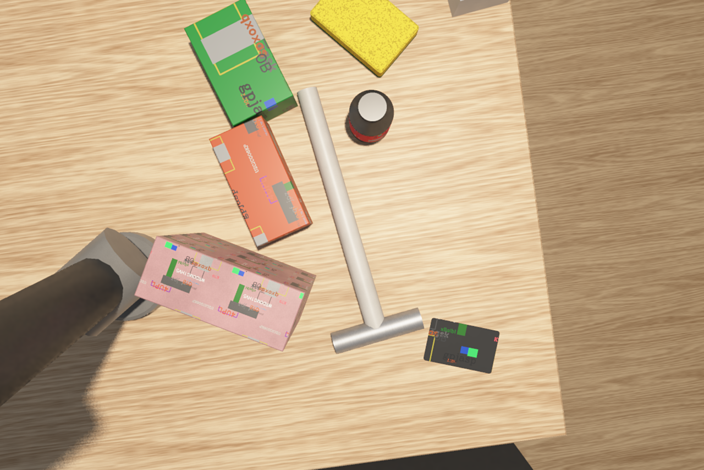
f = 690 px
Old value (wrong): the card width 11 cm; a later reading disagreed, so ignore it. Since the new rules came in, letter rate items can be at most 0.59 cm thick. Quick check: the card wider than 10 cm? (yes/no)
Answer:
no
